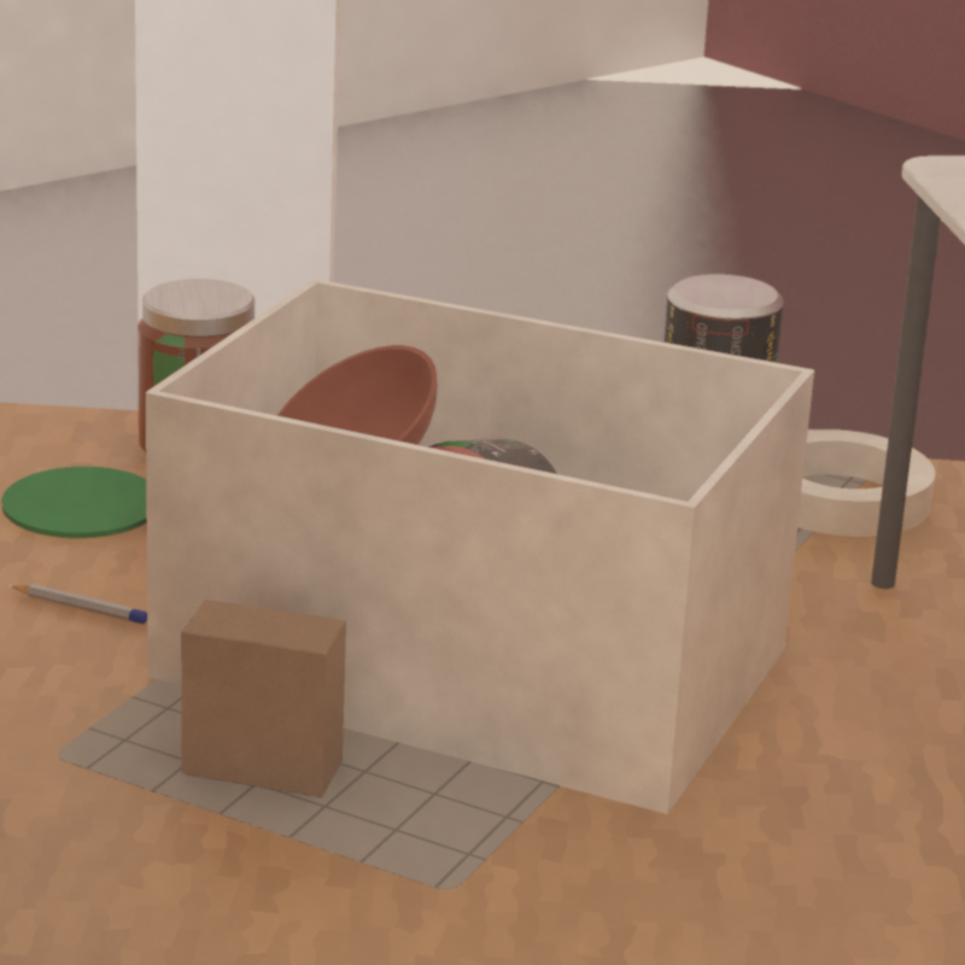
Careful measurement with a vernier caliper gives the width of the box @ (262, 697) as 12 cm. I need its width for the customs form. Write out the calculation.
Physical span ≈ 12.0 cm, as given
Answer: 12.0 cm
